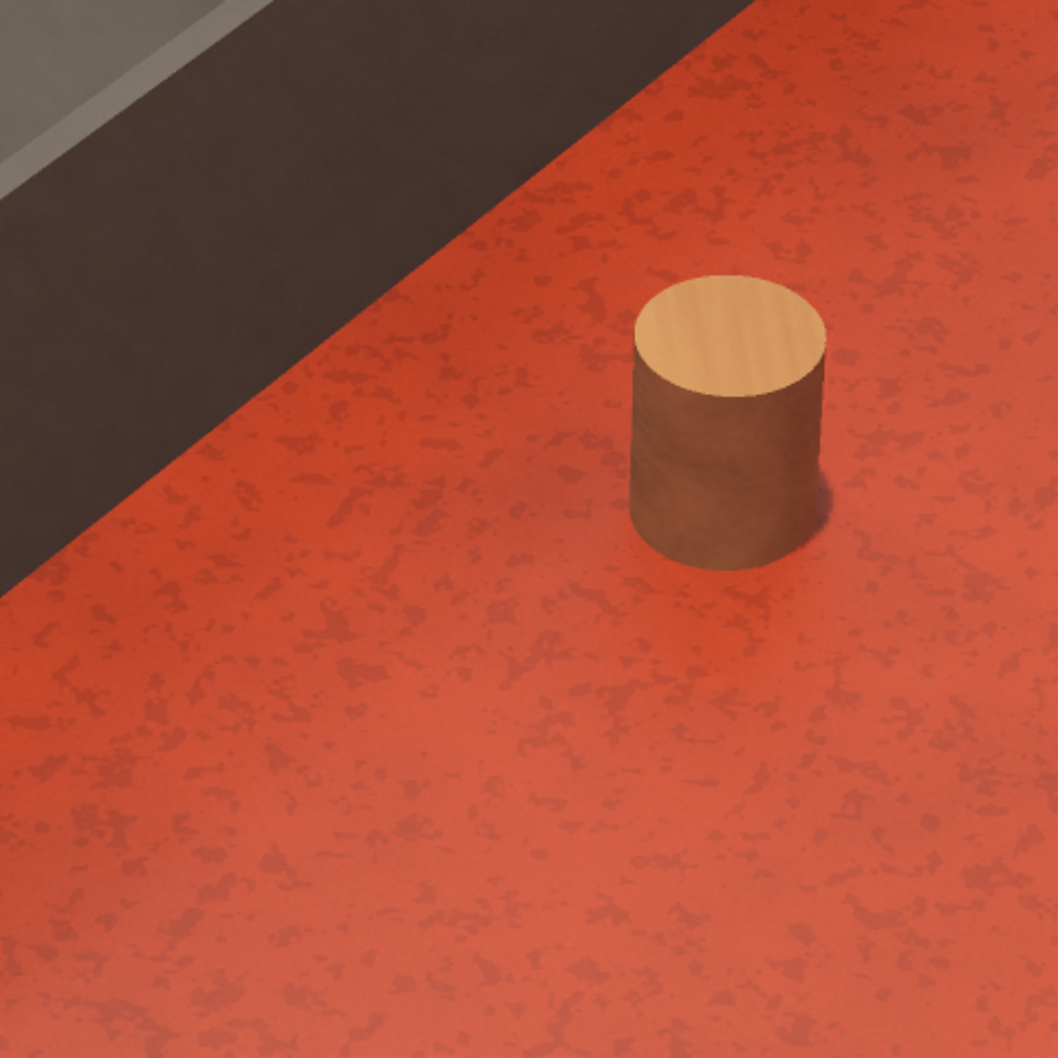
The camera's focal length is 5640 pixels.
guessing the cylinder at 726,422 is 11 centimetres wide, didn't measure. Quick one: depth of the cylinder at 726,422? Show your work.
Real span ≈ 2.9 cm
Edges: (633, 420), (821, 426)
Apparent span = sqrt((821 - 633)^2 + (426 - 420)^2) = 188 px
Distance = focal length * real span / apparent span = 5640 * 2.9 / 188 = 87.0 cm
